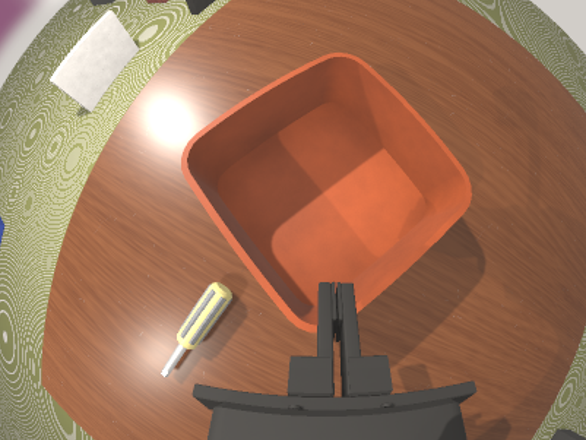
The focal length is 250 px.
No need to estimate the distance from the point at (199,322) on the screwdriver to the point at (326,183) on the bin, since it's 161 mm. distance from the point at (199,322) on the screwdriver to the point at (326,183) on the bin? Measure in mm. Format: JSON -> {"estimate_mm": 161}
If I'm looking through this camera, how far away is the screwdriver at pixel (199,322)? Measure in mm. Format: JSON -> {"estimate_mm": 188}
